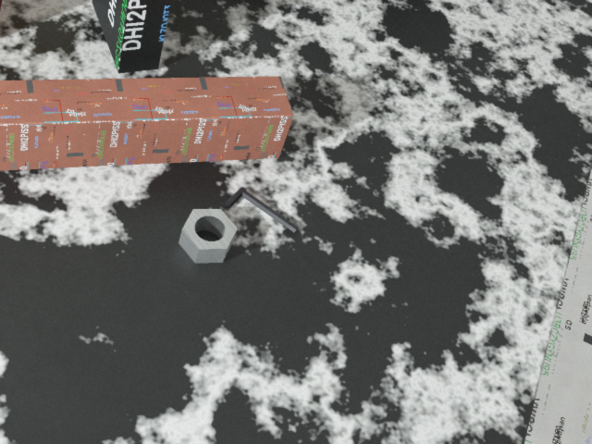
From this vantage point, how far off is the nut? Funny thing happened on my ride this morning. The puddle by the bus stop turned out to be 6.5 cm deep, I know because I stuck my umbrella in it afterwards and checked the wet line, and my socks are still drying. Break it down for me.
Real size ≈ 3.3 cm
Endpoints: (185, 225), (230, 247)
Size in pixels = sqrt((230 - 185)^2 + (247 - 225)^2) = 50 px
Focal length ≈ 970 px
Depth = focal length * real size / size in pixels = 970 * 3.3 / 50 = 64.0 cm
